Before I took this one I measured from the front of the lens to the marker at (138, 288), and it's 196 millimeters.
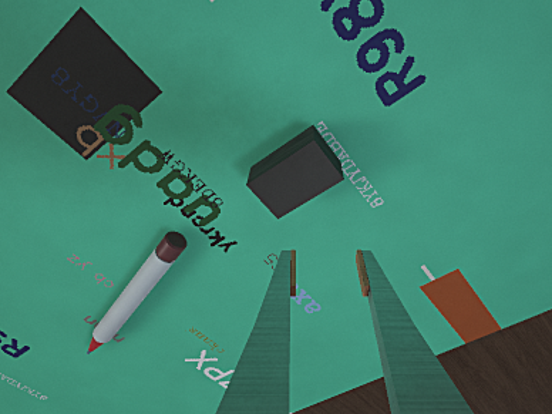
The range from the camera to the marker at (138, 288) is 196 millimeters.
